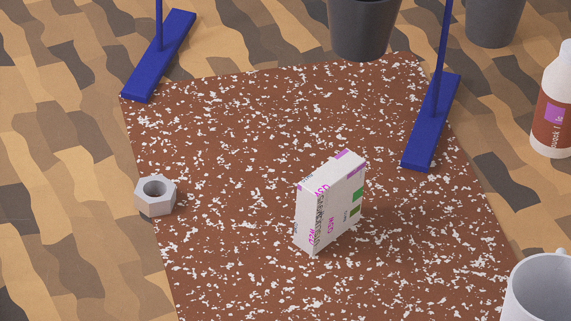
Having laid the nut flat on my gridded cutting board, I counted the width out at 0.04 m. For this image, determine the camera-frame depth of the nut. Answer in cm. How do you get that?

True size = 4.0 cm (as stated)
Opposite edges: (134, 195), (175, 195)
Size in pixels = 175 - 134 = 41 px
Focal length ≈ 1490 px
Depth = focal length · true size / size in pixels = 1490 · 4.0 / 41 = 145.4 cm
